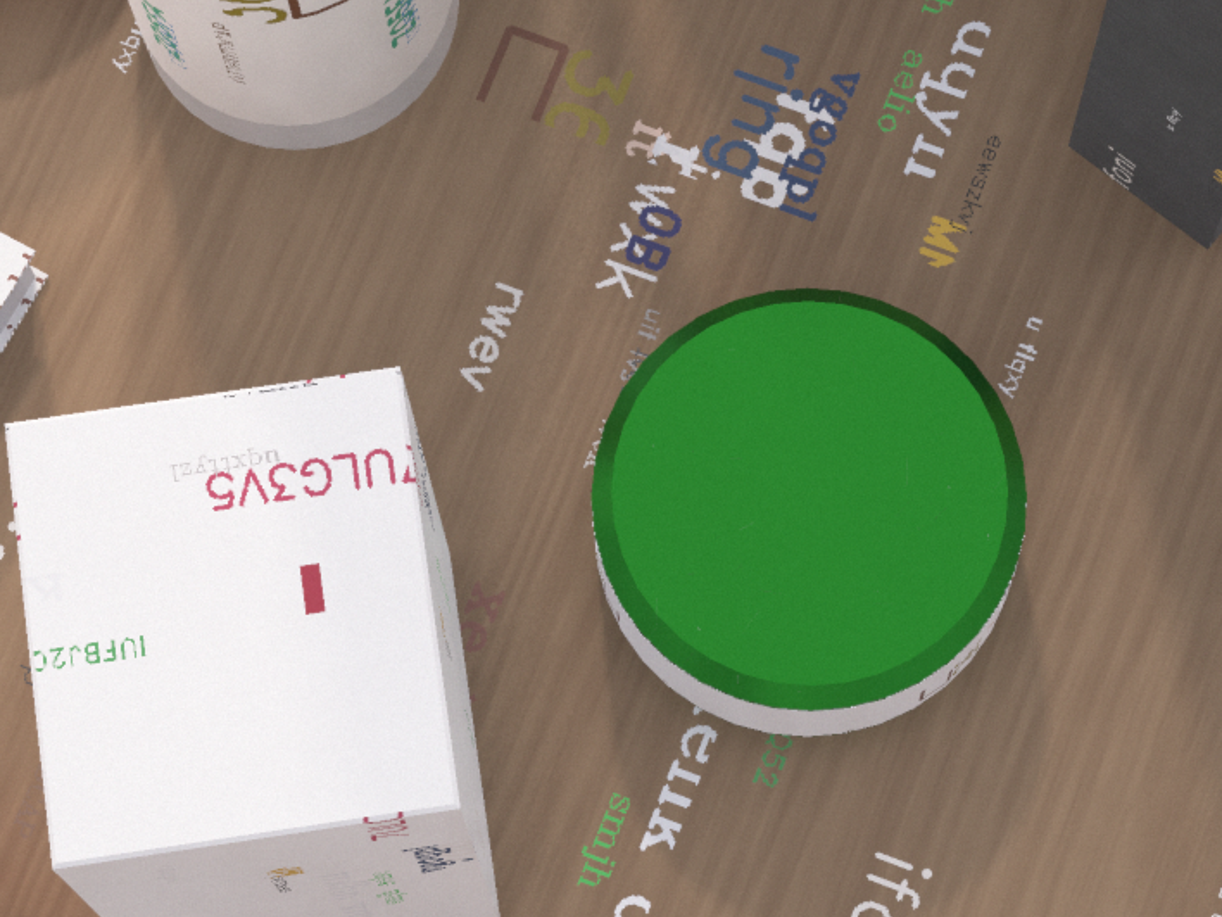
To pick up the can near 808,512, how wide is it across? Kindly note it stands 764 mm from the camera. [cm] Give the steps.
Depth ≈ 76.4 cm (as stated)
Edge pixels: (593, 531), (1025, 492)
Span in the image = √((1025 − 593)² + (531 − 492)²) = 434 px
Focal length ≈ 3930 px
Real span = depth × span in the image ÷ focal length = 76.4 × 434 ÷ 3930 = 8.4 cm
